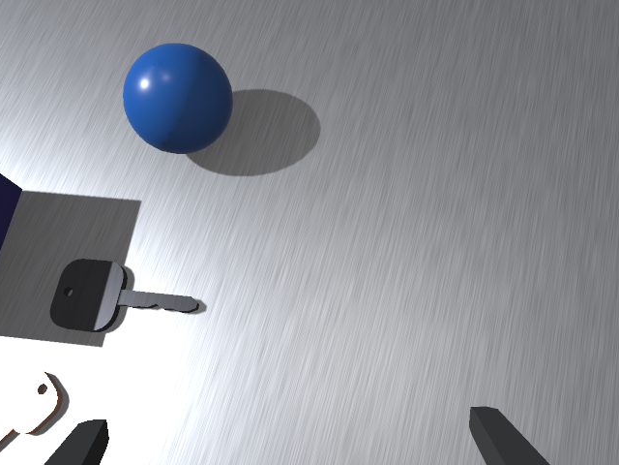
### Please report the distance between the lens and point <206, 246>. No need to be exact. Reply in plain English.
The distance between the lens and point <206, 246> is 9 in.

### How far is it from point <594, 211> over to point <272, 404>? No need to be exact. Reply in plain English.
In the real scene, point <594, 211> and point <272, 404> are separated by 5 in, point to point.

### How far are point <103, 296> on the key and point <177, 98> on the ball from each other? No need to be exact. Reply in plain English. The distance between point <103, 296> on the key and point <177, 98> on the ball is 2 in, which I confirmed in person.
From point <103, 296> on the key to point <177, 98> on the ball it is 2 in.

